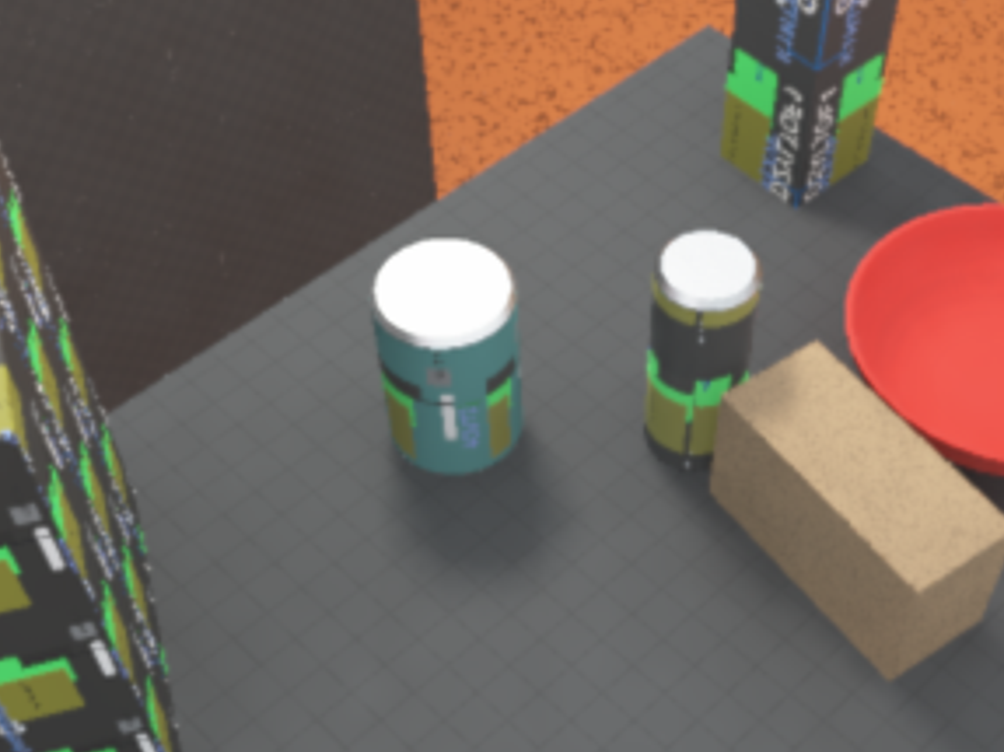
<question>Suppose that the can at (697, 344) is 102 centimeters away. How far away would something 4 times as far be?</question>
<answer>408 centimeters</answer>
